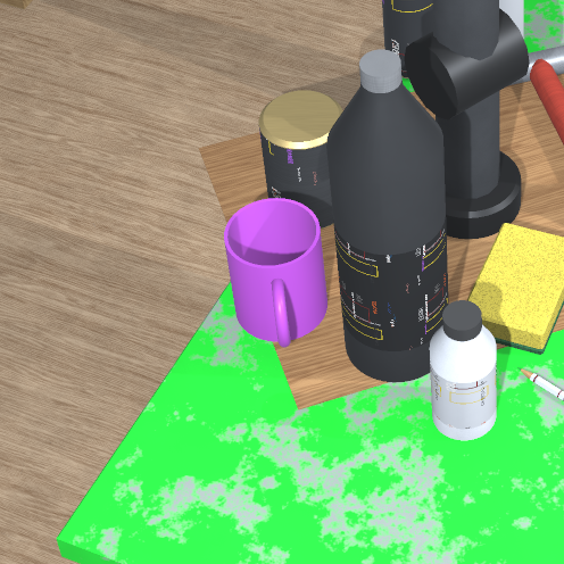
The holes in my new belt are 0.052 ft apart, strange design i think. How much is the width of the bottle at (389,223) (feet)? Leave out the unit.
0.3

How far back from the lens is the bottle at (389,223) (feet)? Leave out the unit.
4.3

